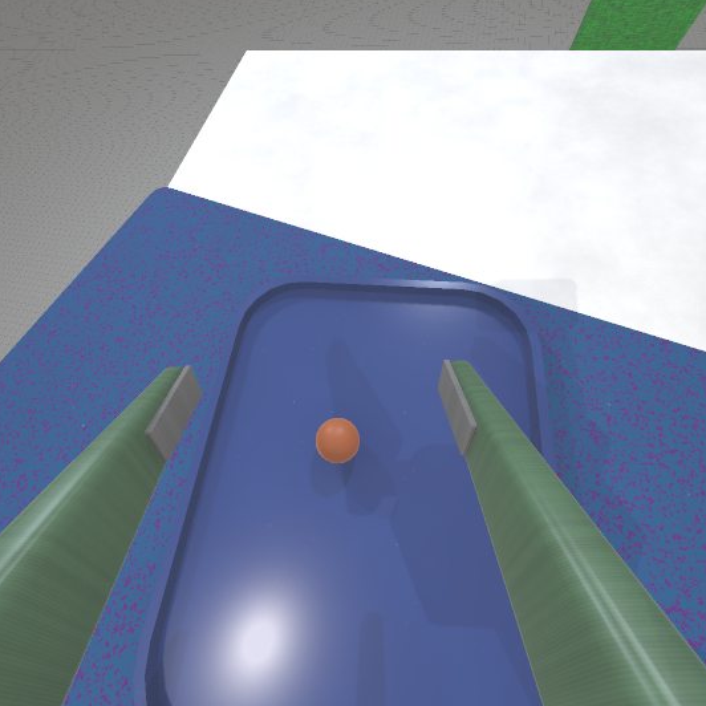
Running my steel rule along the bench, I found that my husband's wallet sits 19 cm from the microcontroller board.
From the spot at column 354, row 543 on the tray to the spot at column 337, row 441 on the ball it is 6 cm.
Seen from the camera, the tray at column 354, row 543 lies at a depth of 17 cm.
